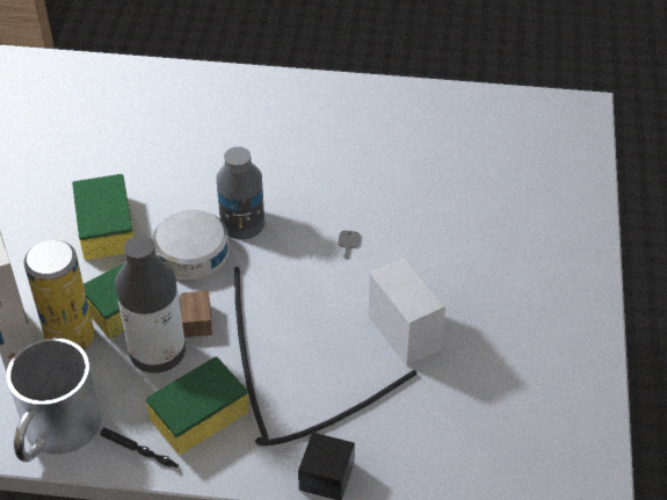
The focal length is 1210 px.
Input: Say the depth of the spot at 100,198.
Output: approximately 1.408 m
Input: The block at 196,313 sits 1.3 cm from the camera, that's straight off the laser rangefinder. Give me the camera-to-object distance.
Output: It looks closer to 1.313 m, so I'd double-check that 1.3 cm.
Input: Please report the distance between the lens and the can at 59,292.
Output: approximately 1.227 m
